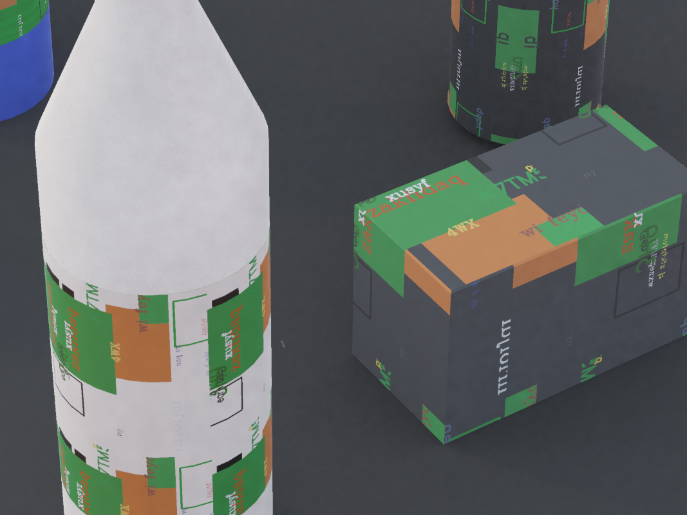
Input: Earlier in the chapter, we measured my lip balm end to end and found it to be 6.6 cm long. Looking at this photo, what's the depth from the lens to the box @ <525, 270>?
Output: 98.5 cm
